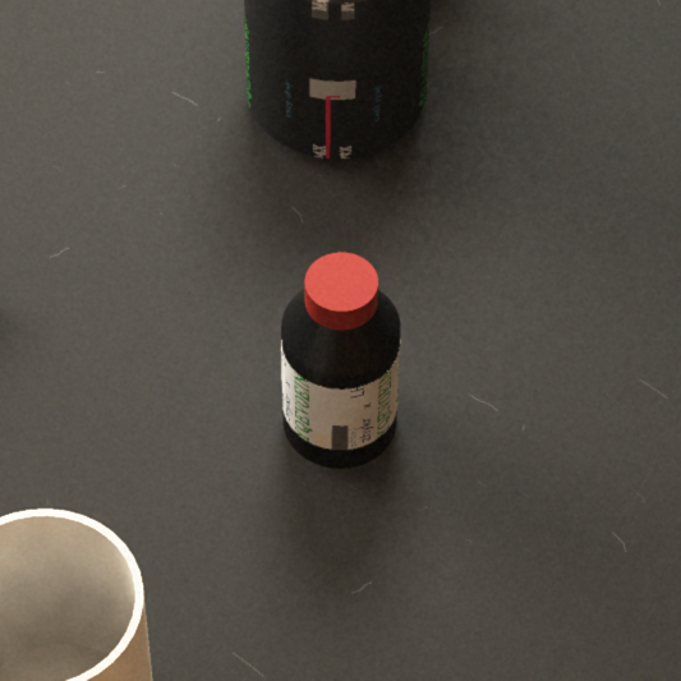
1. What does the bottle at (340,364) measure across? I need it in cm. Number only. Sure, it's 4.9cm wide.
4.9
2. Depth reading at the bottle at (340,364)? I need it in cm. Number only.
108.5
